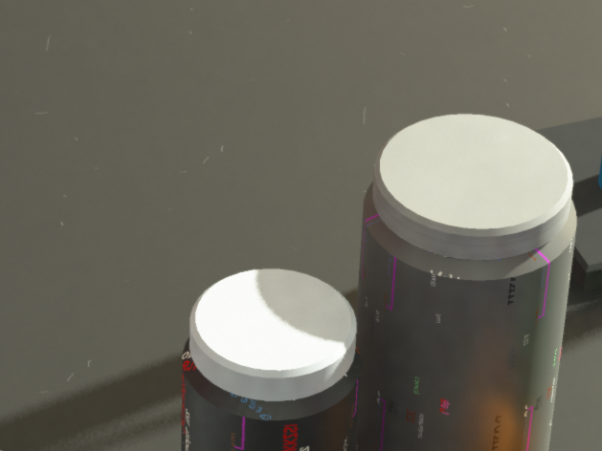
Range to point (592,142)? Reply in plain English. The depth is 1283 millimetres.
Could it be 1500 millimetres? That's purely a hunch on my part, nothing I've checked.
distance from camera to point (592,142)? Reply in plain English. Approximately 1283 millimetres.
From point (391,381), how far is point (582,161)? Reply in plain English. I get 237 millimetres.
